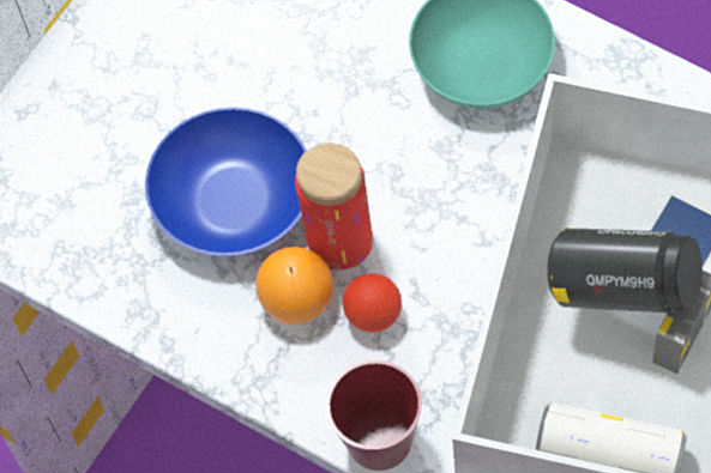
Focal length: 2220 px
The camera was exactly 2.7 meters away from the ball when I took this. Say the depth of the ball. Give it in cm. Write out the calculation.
Distance from the camera = 270.0 cm (your figure)
So the depth is 270.0 cm.
